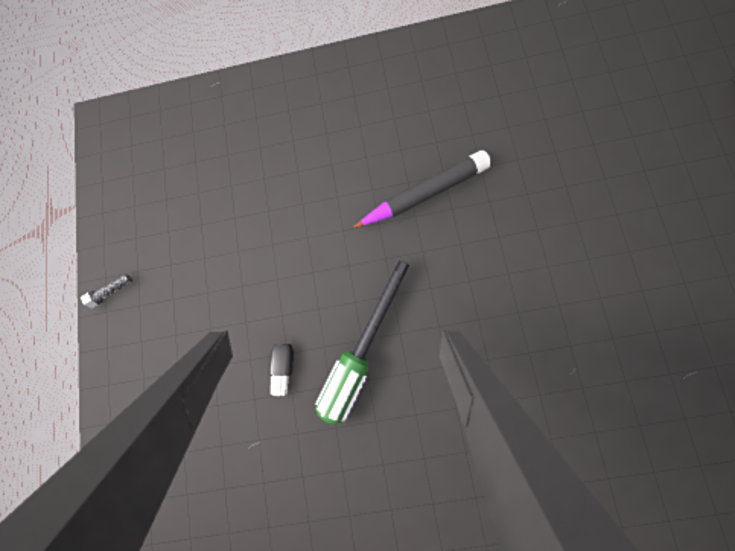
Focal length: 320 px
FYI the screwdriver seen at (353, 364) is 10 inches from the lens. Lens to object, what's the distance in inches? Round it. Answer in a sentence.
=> The screwdriver seen at (353, 364) has a depth from the camera of 10 inches.
